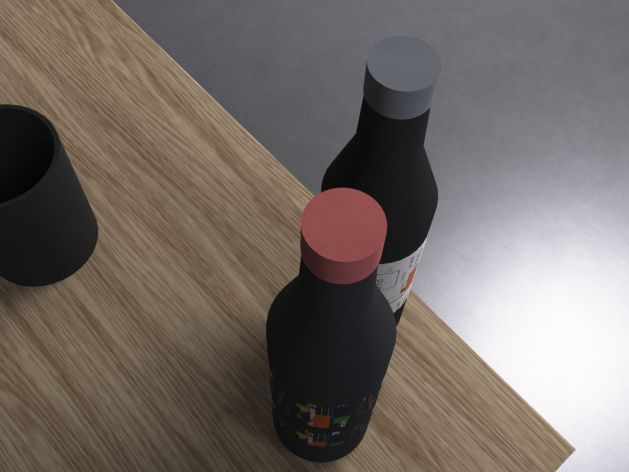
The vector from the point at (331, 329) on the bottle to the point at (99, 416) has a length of 22.2 cm.
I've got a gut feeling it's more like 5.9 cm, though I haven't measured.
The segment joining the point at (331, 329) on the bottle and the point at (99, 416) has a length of 22.2 cm.
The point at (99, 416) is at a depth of 44.7 cm.
